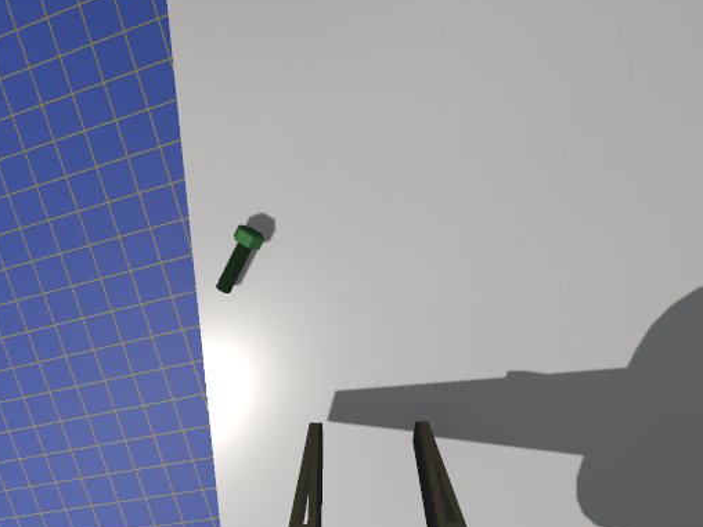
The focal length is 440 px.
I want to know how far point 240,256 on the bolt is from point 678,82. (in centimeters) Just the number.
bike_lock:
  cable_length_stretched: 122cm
12.4
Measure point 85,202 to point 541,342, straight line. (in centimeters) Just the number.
14.8
